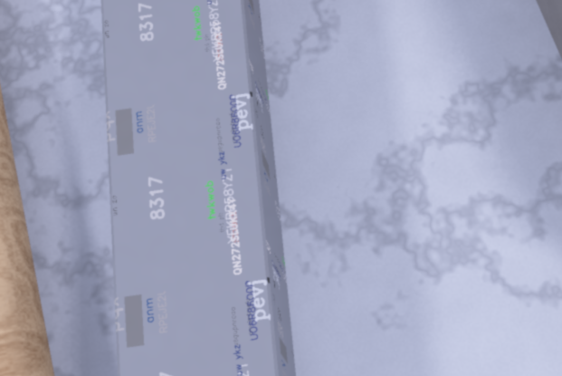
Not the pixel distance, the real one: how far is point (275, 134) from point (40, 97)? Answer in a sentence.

From point (275, 134) to point (40, 97) it is 8 cm.

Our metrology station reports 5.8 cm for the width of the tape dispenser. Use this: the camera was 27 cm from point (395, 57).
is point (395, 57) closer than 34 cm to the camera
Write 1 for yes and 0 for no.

1

